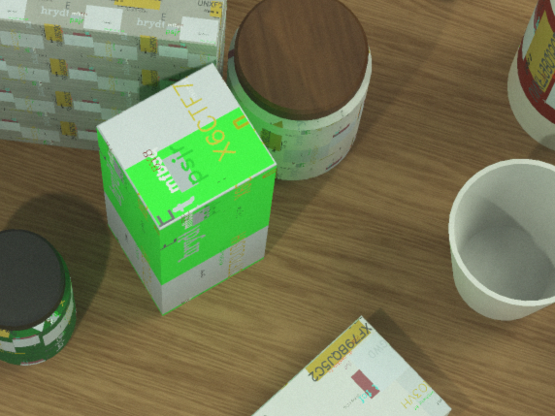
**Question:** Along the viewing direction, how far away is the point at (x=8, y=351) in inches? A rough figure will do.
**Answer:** 47

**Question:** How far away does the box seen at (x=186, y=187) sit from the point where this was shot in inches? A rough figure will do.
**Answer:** 42

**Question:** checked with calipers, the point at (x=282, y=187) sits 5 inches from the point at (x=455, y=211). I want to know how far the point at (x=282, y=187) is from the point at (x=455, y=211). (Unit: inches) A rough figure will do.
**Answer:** 5

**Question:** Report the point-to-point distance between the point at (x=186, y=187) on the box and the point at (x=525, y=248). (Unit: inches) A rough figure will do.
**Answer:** 10

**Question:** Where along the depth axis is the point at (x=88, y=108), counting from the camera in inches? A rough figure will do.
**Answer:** 44

